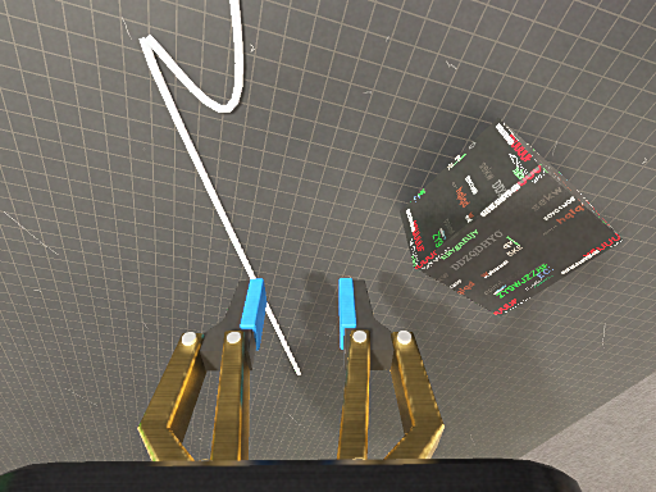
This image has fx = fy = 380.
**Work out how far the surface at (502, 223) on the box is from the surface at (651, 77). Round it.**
0.09 m

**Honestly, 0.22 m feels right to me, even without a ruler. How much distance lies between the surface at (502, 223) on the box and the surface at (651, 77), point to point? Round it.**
0.09 m

